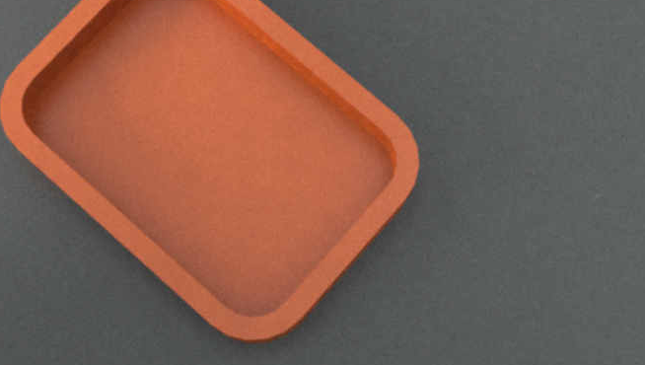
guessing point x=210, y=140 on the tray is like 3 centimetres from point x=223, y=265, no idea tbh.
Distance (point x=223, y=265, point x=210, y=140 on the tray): 4 centimetres
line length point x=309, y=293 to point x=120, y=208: 7 centimetres
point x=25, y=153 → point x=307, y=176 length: 9 centimetres
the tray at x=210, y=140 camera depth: 35 centimetres
